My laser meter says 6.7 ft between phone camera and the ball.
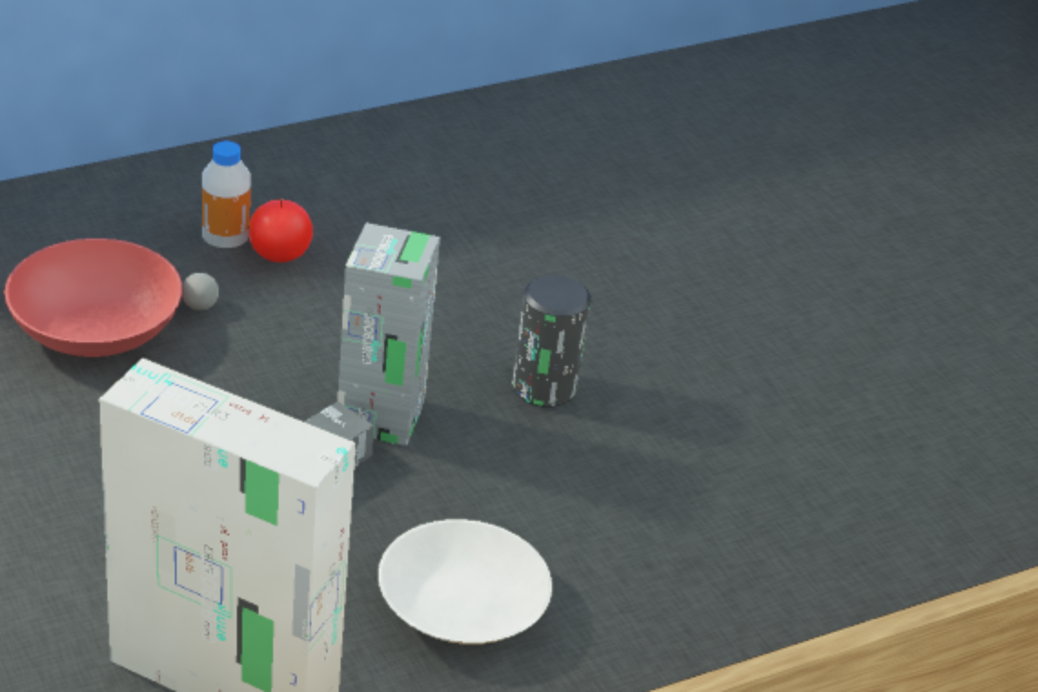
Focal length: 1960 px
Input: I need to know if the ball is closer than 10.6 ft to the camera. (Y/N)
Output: Y
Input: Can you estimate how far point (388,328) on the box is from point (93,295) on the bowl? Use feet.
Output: approx. 1.3 ft
